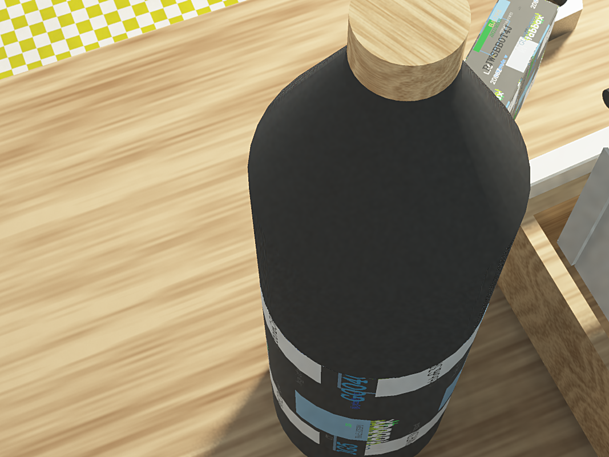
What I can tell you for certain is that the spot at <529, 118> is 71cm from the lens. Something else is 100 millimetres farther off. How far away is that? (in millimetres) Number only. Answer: 810
